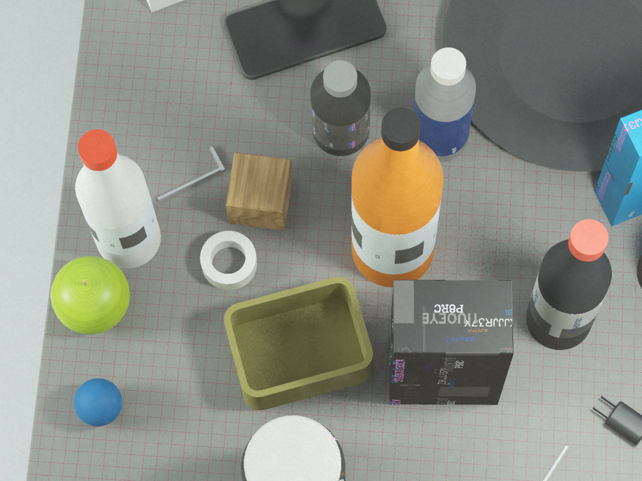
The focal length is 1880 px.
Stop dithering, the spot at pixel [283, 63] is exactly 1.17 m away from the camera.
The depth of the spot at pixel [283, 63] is 1.17 m.
